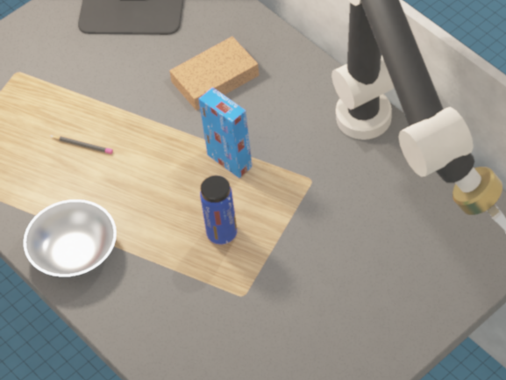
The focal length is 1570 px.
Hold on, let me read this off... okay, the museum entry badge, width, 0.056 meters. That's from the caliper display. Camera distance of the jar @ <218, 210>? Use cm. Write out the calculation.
Real size ≈ 5.7 cm
Opposite edges: (203, 211), (233, 207)
Size in the image = sqrt((233 - 203)^2 + (211 - 207)^2) = 30 px
Distance from the camera = focal length * real size / size in the image = 1570 * 5.7 / 30 = 298.3 cm
